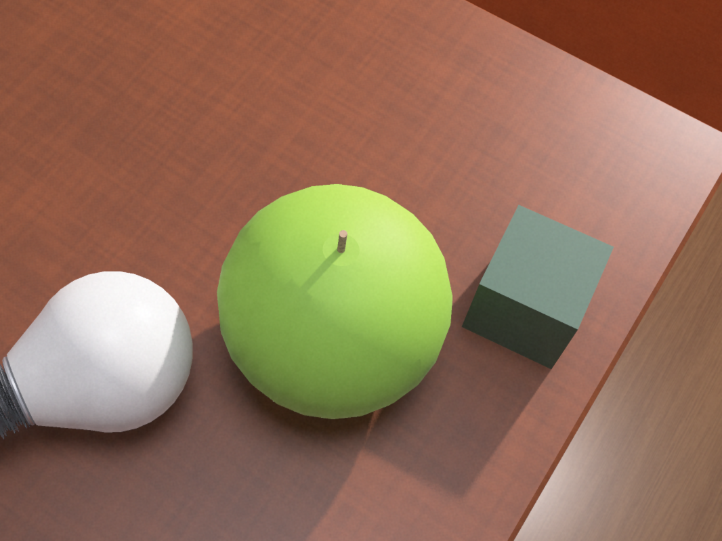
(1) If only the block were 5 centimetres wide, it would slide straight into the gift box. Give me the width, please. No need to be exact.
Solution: 4 centimetres.
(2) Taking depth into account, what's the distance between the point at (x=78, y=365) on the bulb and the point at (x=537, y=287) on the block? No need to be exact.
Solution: 16 centimetres.
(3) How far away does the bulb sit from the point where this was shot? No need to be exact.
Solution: 33 centimetres.
